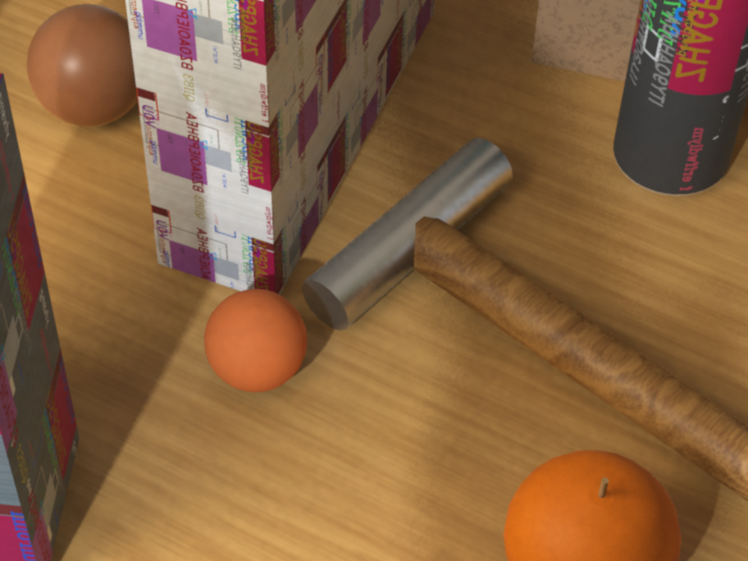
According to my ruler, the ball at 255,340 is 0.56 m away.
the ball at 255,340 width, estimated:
0.033 m
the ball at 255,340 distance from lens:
0.56 m
